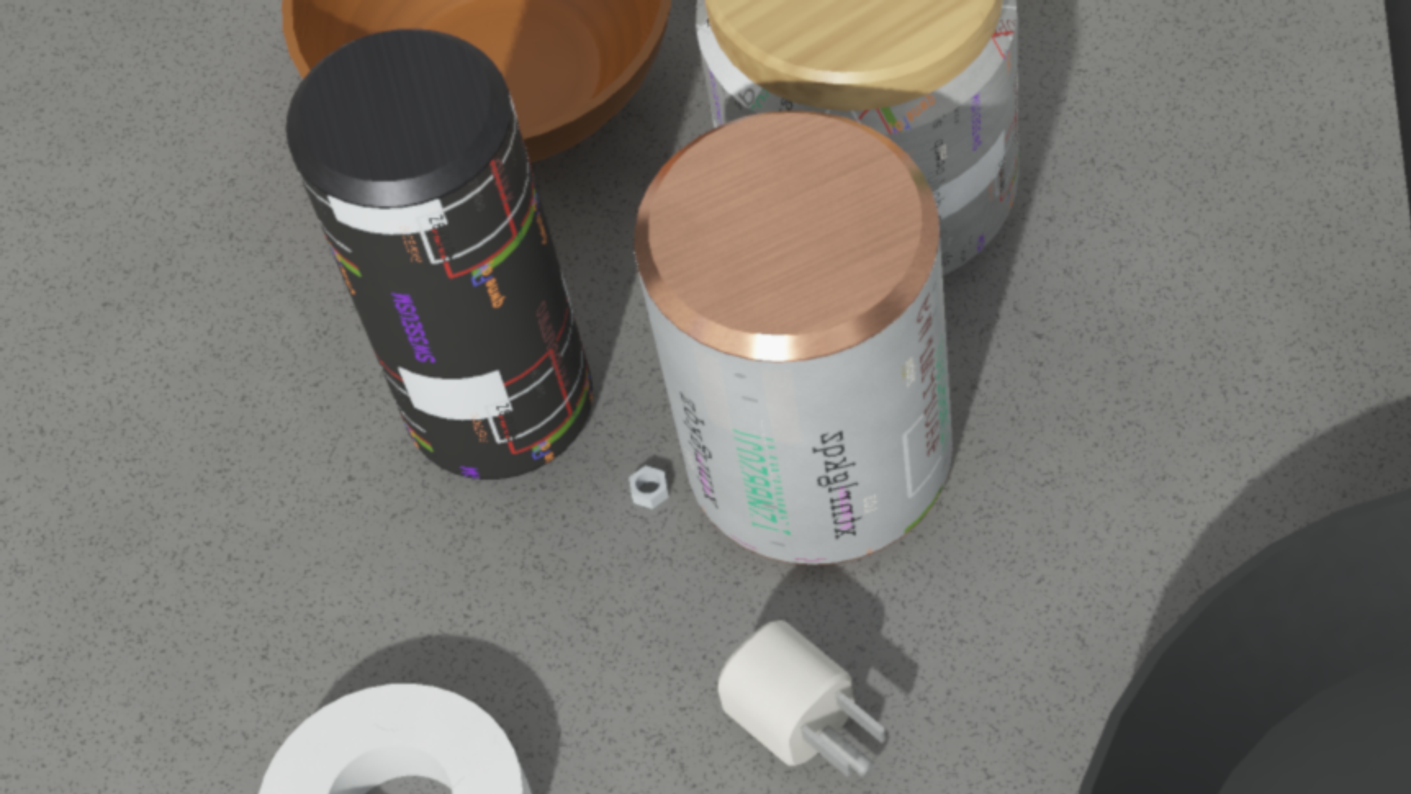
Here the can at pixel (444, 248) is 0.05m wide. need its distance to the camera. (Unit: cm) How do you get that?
Physical size: about 5.0 cm (as stated)
Endpoints: (349, 292), (544, 215)
Apparent size = sqrt((544 - 349)^2 + (292 - 215)^2) = 210 px
Focal length: about 2550 px
Depth = focal length * physical size / apparent size = 2550 * 5.0 / 210 = 60.7 cm
